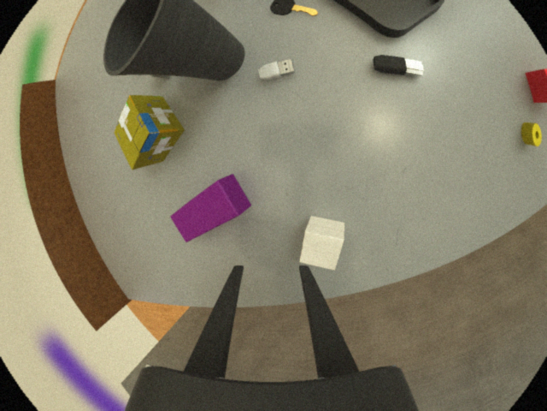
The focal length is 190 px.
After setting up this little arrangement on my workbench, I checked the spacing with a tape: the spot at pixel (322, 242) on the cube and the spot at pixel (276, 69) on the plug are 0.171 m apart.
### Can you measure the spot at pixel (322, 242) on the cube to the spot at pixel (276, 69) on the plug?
0.171 m

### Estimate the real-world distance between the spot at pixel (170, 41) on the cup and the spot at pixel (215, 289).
0.354 m

